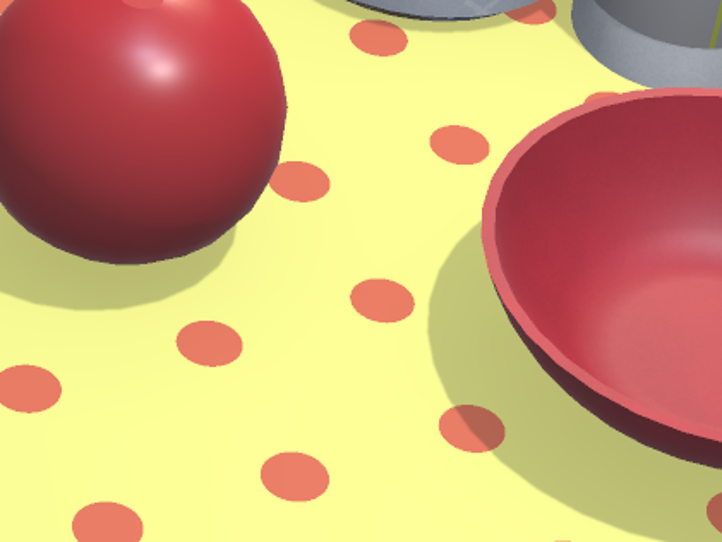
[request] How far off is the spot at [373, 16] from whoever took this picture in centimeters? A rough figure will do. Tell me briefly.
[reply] 82cm or so.
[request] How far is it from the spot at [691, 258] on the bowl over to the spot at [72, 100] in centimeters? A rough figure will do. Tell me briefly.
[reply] Estimated: 16cm.
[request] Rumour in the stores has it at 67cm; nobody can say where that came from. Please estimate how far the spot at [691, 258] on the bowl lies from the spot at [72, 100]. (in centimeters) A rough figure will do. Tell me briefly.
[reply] 16cm
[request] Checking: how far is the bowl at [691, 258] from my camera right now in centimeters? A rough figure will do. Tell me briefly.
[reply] 76cm from the camera.
